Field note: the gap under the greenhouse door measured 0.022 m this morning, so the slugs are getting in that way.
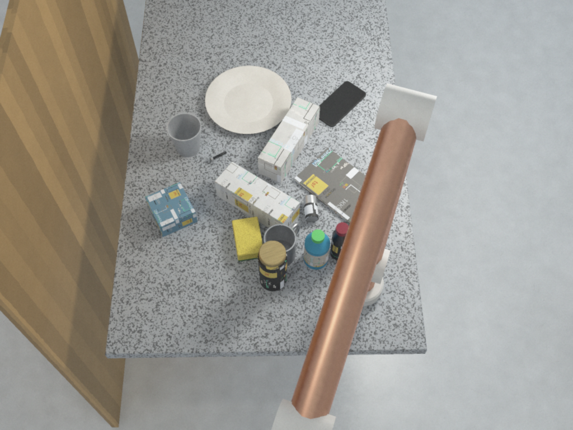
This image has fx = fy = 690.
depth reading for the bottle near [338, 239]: 1.6 m
